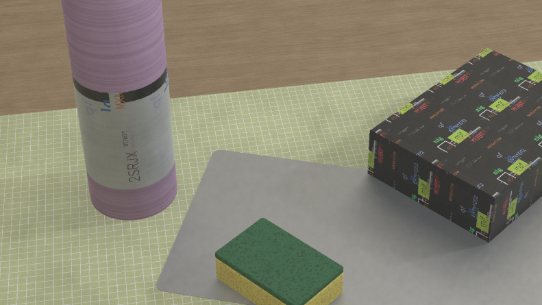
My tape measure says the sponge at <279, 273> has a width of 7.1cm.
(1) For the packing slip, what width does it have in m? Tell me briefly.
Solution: 0.071 m wide.
